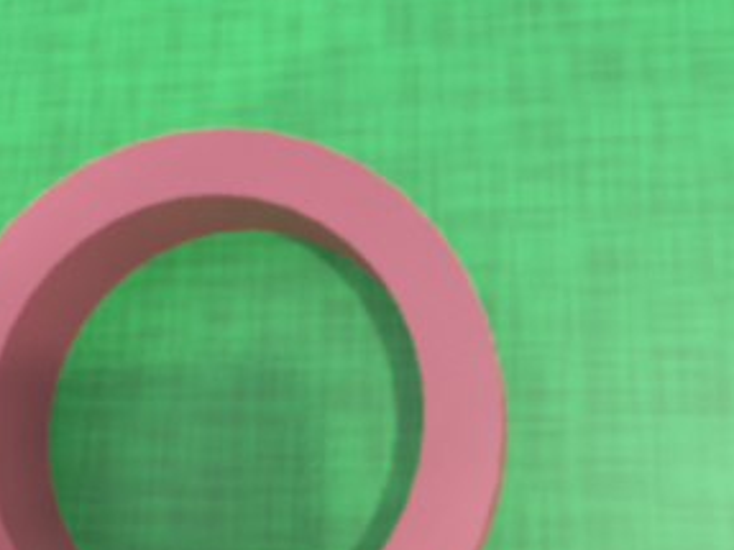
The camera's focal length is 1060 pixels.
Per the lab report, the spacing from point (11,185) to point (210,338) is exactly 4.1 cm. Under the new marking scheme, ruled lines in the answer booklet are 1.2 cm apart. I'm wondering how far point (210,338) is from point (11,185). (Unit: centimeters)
4.1
